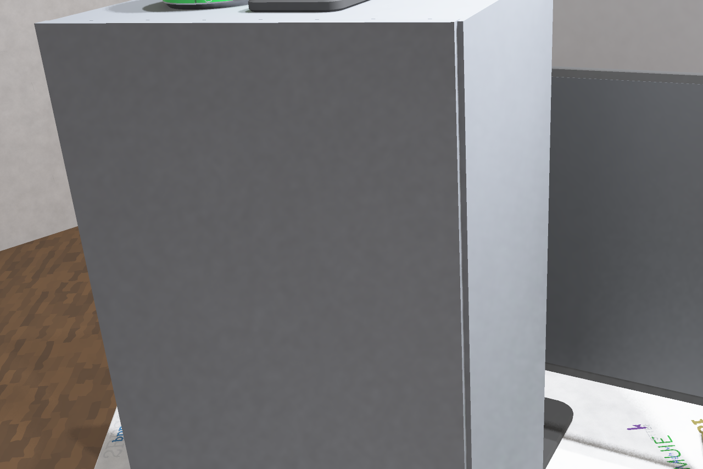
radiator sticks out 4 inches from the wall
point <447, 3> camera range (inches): 21
